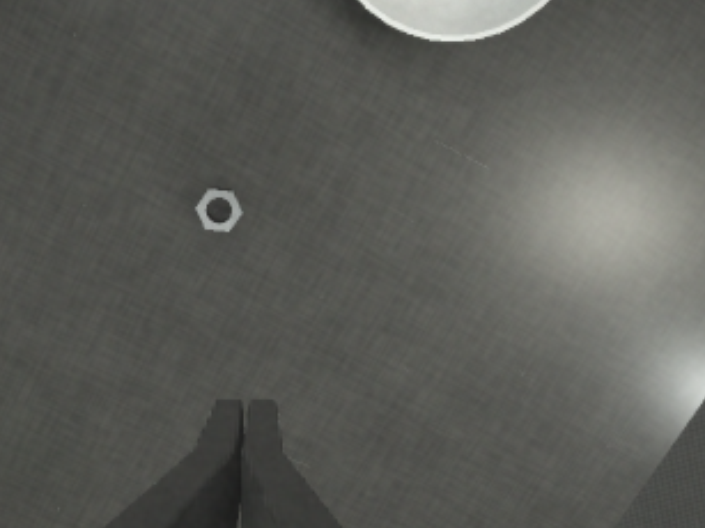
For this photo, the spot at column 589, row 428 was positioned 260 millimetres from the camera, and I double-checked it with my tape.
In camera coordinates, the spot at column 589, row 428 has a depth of 260 millimetres.
